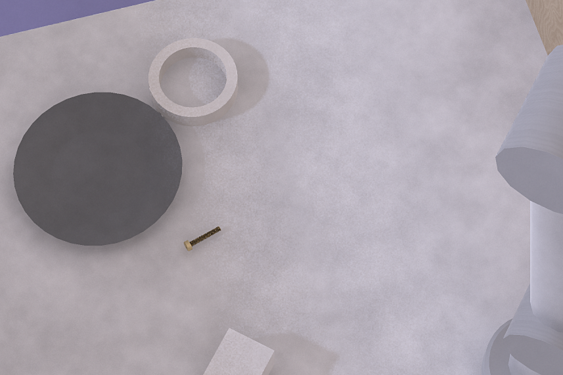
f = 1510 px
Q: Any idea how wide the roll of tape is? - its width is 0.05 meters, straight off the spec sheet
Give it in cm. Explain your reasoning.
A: Physical size: about 5.0 cm, as given
There's nothing to calculate: the width is 5.0 cm.
